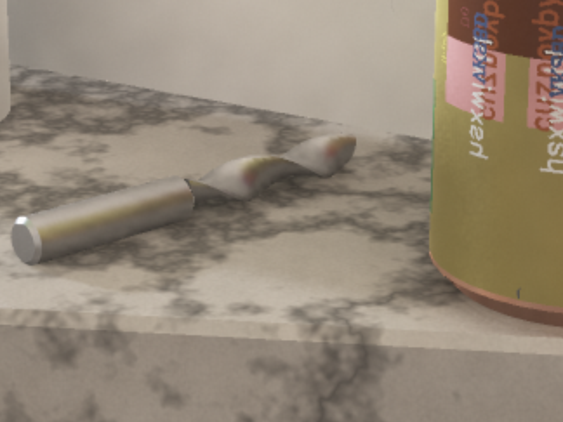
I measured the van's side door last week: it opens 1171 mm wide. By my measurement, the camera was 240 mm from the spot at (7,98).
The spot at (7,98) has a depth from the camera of 240 mm.
